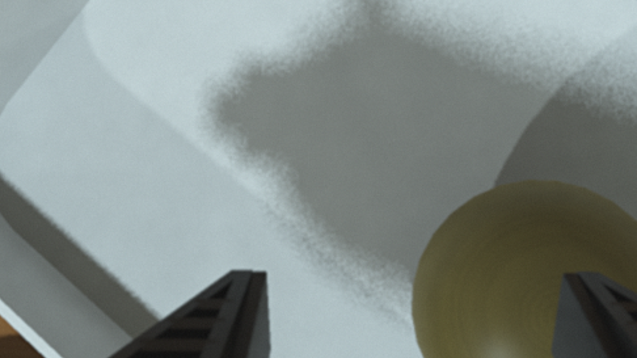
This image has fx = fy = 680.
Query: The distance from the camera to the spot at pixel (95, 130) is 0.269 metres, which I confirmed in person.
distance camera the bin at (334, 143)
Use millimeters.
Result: 252
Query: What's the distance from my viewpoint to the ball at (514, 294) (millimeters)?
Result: 166
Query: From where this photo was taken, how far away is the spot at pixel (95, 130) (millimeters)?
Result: 269
